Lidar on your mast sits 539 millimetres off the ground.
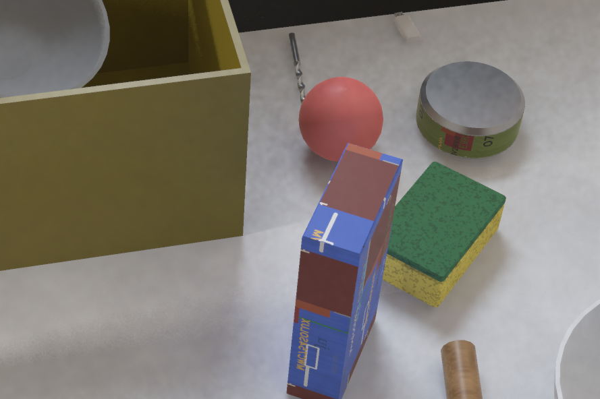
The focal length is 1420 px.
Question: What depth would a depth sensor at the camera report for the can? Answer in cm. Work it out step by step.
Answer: Physical size: about 8.3 cm
Edges: (419, 98), (521, 121)
Size in the image = sqrt((521 - 419)^2 + (121 - 98)^2) = 105 px
Distance from the camera = focal length * physical size / size in the image = 1420 * 8.3 / 105 = 112.2 cm
